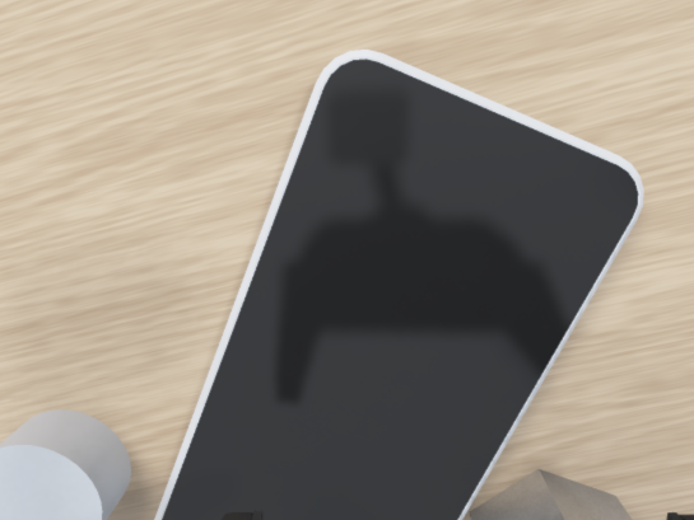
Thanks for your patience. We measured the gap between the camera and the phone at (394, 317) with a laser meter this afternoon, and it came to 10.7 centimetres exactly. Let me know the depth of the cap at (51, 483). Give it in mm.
About 115 mm

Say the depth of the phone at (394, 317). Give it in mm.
107 mm

